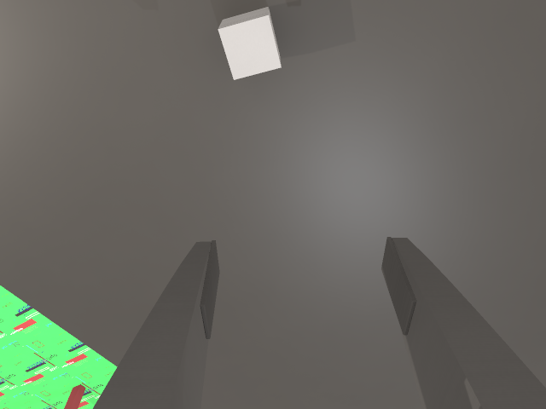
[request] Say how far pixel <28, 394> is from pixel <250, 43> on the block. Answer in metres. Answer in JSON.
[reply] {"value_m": 2.369}
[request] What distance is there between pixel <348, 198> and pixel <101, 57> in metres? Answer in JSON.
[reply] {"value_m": 0.178}
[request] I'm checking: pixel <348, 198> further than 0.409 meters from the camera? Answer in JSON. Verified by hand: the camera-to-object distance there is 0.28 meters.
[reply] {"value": false}
